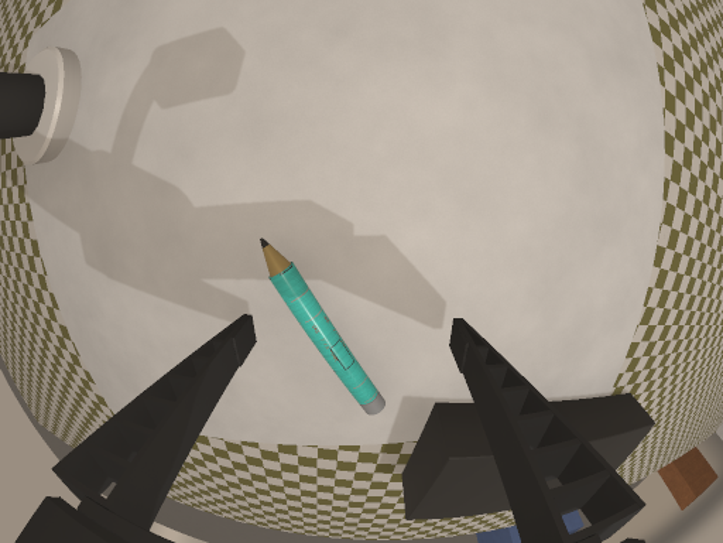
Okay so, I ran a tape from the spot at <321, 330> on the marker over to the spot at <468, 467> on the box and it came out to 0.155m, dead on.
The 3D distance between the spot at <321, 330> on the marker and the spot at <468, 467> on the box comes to 0.155m.
